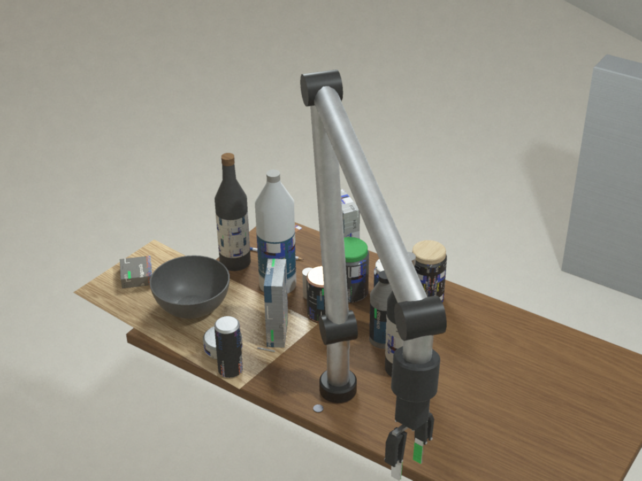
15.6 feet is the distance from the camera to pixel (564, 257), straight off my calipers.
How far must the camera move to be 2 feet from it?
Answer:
That would be 13.6 feet.
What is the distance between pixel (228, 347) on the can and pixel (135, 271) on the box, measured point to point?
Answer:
Straight line: 1.7 feet.
